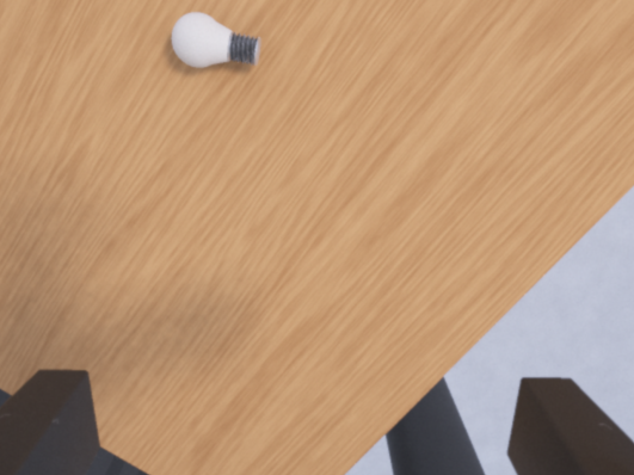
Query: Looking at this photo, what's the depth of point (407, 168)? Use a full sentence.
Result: Point (407, 168) sits 26.9 cm from the camera.
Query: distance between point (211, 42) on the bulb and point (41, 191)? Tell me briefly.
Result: Straight-line distance, point (211, 42) on the bulb to point (41, 191): 13.2 cm.
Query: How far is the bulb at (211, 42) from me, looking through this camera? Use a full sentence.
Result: Seen from the camera, the bulb at (211, 42) lies at a depth of 22.6 cm.
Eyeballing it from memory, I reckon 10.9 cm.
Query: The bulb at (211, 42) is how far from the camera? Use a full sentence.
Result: The z-distance from the camera to the bulb at (211, 42) is 22.6 cm.
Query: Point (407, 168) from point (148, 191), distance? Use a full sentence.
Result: A straight line from point (407, 168) to point (148, 191) would be 14.4 cm long.
